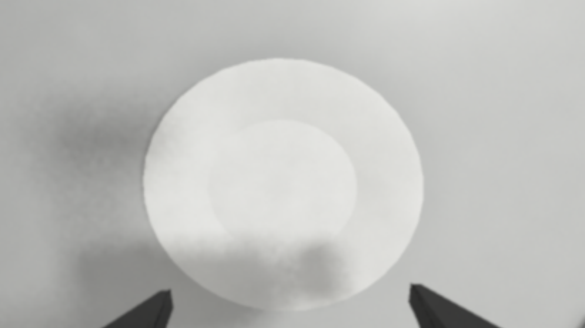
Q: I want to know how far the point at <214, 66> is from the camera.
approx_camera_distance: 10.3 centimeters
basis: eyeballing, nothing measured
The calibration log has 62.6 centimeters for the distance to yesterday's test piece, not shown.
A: roughly 20.9 centimeters
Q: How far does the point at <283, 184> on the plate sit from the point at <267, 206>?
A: roughly 1.9 centimeters
